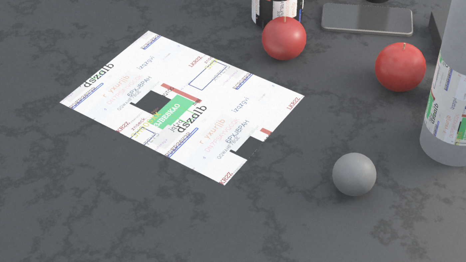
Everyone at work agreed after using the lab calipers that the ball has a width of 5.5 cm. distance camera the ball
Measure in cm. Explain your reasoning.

True size = 5.5 cm, as given
Opposite edges: (332, 174), (376, 174)
Size in the image = 376 - 332 = 44 px
Focal length ≈ 730 px
Depth = focal length * true size / size in the image = 730 * 5.5 / 44 = 91.2 cm
